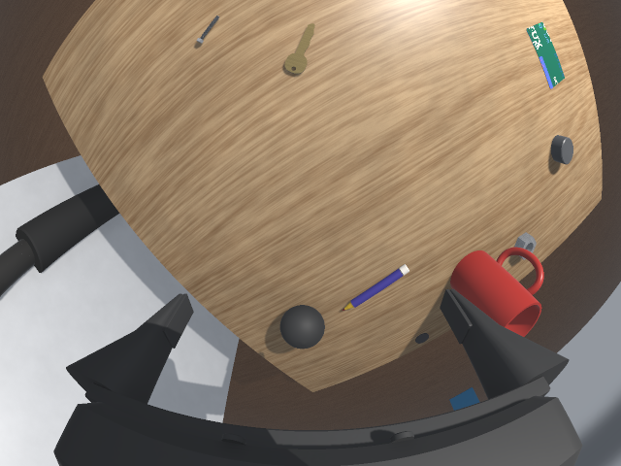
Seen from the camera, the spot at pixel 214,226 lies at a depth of 24cm.
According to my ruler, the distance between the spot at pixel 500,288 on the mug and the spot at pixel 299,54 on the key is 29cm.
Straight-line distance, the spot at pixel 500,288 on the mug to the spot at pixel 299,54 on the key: 29cm.
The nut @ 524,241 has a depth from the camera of 24.5cm.
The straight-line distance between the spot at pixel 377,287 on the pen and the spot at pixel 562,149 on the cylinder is 30.4cm.
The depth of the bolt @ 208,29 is 14.9cm.
